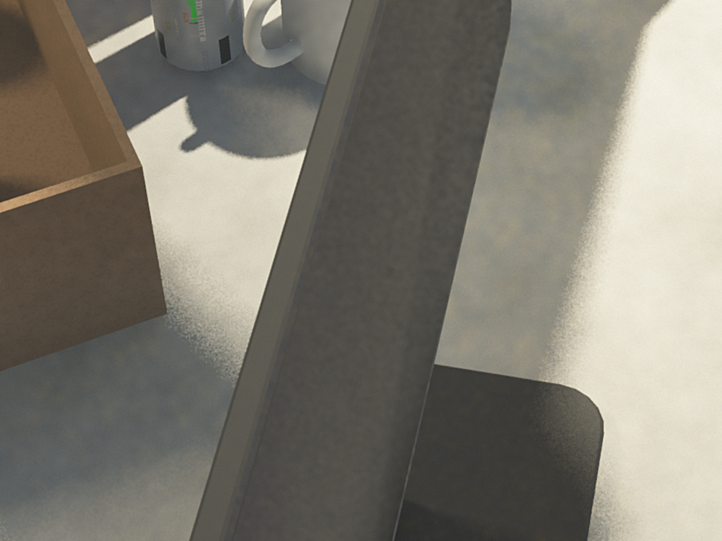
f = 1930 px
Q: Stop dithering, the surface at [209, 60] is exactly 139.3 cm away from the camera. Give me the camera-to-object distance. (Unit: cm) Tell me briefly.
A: The camera is 139.3 cm from the surface at [209, 60].
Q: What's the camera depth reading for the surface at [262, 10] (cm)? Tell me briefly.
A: 132.1 cm from the camera.
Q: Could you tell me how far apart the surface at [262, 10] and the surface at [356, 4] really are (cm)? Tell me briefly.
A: 63.3 cm
